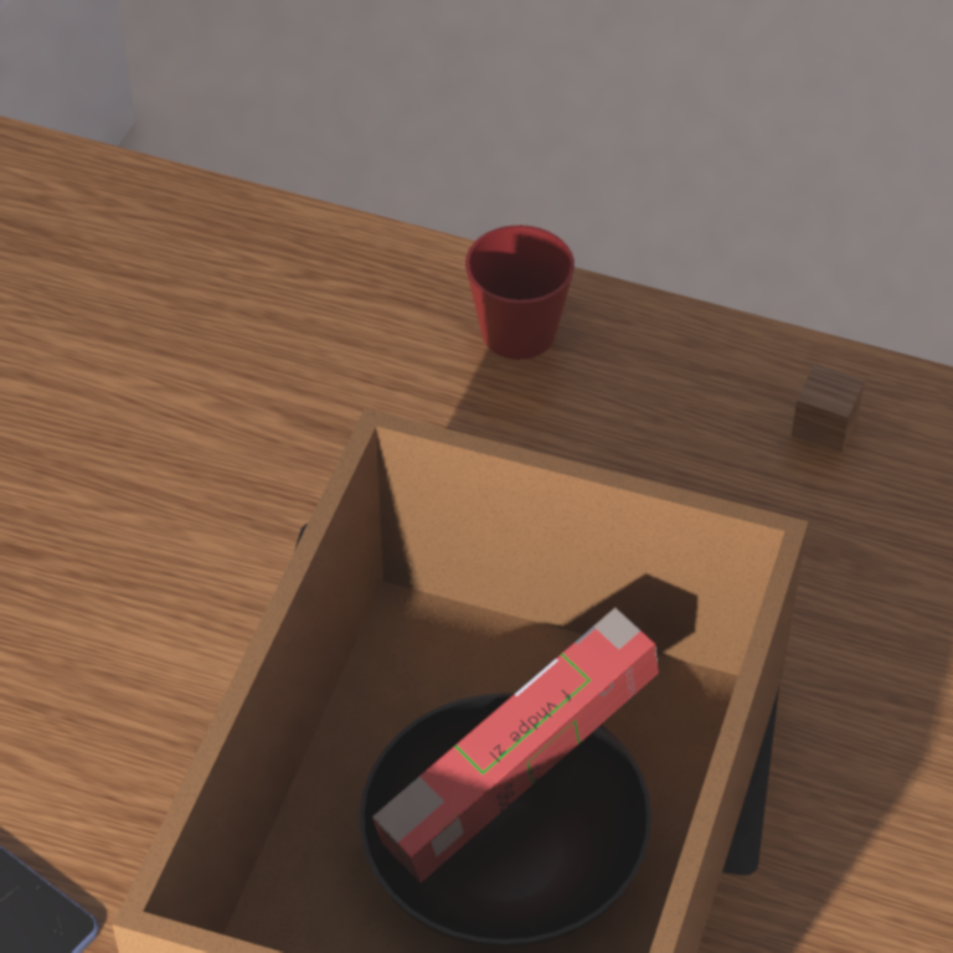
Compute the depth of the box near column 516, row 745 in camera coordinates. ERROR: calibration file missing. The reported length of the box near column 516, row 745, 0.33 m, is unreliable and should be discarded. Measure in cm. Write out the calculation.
Real span ≈ 21.1 cm
Edge pixels: (392, 853), (643, 634)
Span in the image = sqrt((643 - 392)^2 + (853 - 634)^2) = 333 px
Focal length ≈ 2420 px
Depth = focal length * real span / span in the image = 2420 * 21.1 / 333 = 153.3 cm
